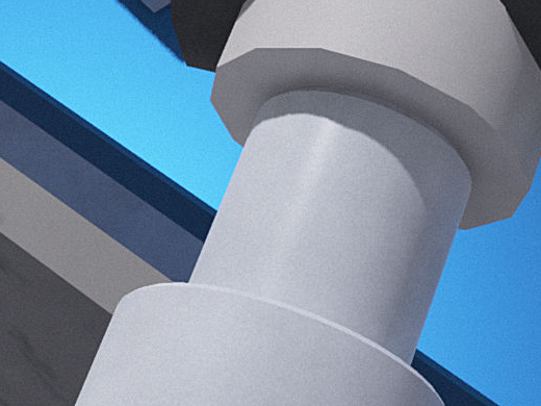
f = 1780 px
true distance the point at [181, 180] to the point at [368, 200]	315 mm
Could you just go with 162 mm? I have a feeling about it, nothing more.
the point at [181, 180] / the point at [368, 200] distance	315 mm
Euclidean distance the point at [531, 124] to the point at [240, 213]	73 mm
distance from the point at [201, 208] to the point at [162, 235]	804 mm
